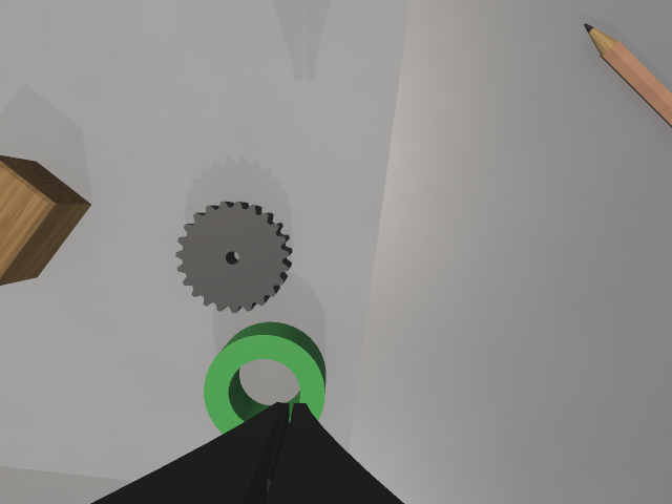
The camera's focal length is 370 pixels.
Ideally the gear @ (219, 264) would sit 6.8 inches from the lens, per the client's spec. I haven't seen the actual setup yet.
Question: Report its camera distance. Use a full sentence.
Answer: The gear @ (219, 264) has a depth from the camera of 6.4 inches.

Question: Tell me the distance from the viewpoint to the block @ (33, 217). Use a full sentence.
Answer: In camera coordinates, the block @ (33, 217) has a depth of 5.9 inches.

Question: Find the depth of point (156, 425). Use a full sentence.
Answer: Point (156, 425) has a depth from the camera of 7.3 inches.

